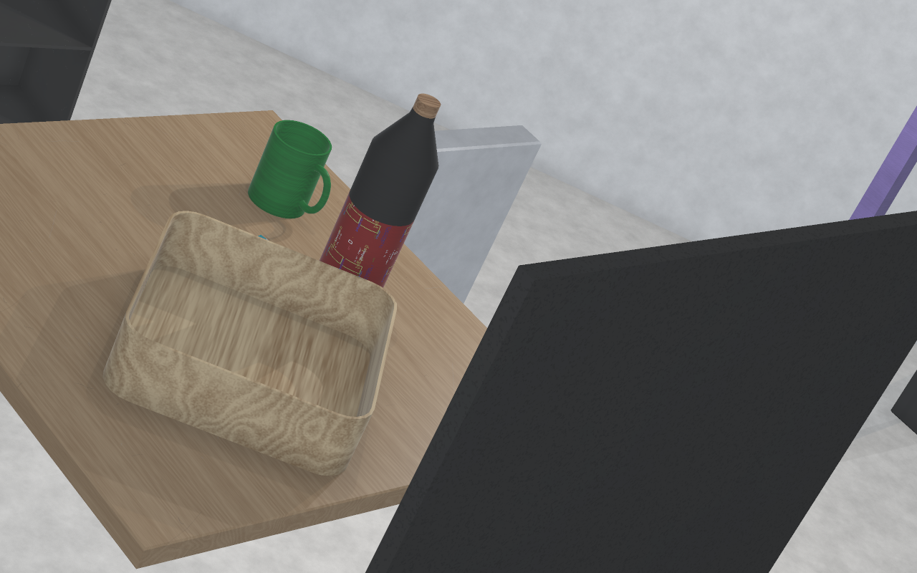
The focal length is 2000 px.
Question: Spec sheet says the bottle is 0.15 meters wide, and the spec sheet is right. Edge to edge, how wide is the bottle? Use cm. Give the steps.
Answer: Actual size ≈ 15.0 cm (from the question)
Answer: 15.0 cm
